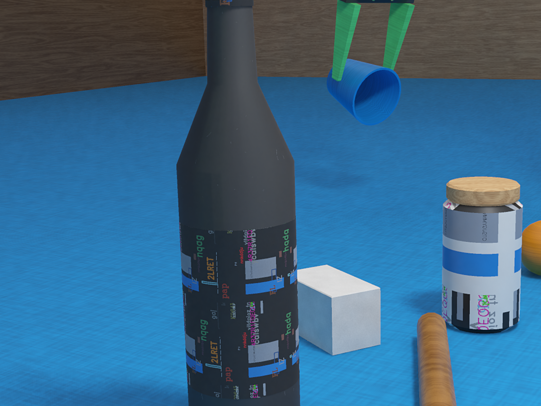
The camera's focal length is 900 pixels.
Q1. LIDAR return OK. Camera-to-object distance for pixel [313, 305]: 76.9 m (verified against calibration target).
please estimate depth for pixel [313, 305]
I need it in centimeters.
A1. That 76.9 m doesn't fit this picture. I'd estimate 76.9 cm.

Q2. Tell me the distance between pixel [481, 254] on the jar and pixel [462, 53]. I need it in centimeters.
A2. 312.4 cm

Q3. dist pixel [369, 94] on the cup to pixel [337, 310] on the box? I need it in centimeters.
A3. 66.1 cm

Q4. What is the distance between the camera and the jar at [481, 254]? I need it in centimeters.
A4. 77.2 cm

